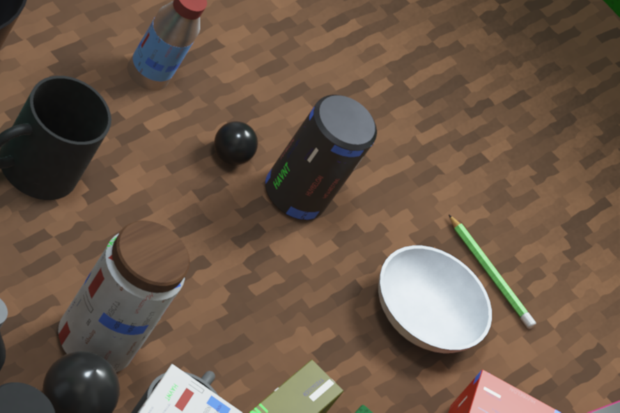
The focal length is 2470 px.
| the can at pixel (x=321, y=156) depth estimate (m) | 2.33 |
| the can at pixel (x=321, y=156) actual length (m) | 0.13 |
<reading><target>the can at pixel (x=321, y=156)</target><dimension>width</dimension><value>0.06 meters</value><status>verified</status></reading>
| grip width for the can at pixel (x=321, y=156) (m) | 0.06 |
